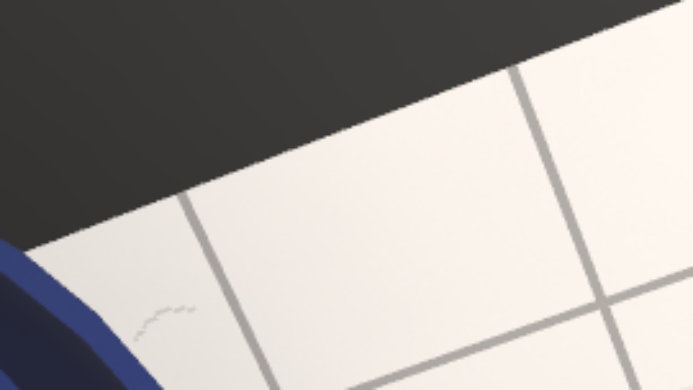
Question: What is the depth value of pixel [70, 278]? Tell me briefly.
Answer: Estimated at 17.8 centimetres.

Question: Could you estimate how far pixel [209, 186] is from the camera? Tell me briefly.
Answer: 17.3 centimetres, roughly.

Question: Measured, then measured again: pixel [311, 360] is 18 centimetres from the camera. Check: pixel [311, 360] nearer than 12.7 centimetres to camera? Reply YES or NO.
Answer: NO

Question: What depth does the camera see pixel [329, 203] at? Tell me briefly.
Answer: 17.3 centimetres.

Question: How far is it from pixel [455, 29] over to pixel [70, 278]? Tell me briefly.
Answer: 5.8 centimetres

